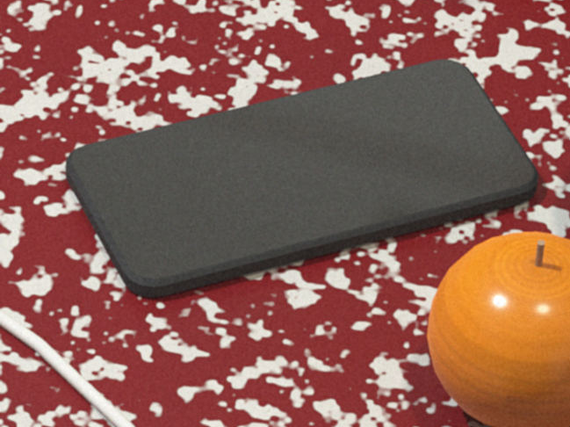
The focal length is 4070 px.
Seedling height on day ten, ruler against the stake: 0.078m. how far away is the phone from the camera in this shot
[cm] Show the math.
True size ≈ 16.0 cm
Opposite edges: (93, 228), (506, 124)
Size in pixels = √((506 - 93)² + (228 - 124)²) = 426 px
Distance from the camera = focal length × true size / size in pixels = 4070 × 16.0 / 426 = 152.9 cm
